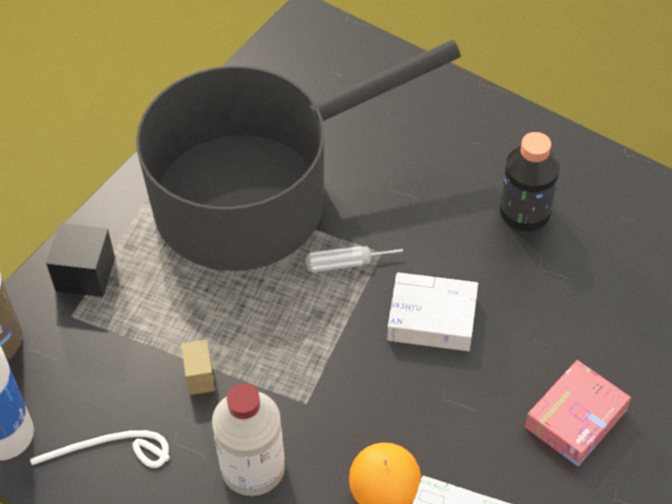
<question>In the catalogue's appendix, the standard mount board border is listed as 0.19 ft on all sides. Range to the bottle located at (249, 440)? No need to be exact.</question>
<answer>Around 4 ft</answer>
